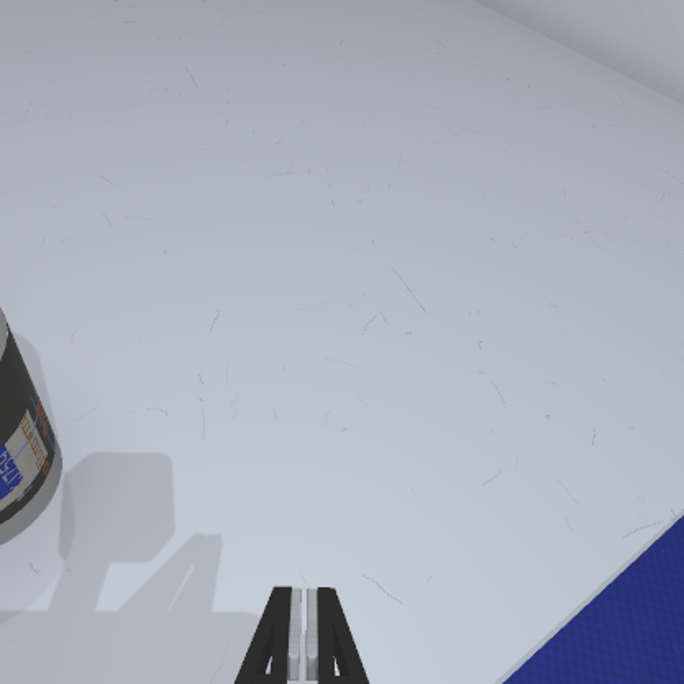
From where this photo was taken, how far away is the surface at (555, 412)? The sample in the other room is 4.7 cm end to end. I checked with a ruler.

about 30.6 cm

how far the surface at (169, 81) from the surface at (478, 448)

about 42.9 cm

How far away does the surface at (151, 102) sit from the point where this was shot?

about 45.9 cm

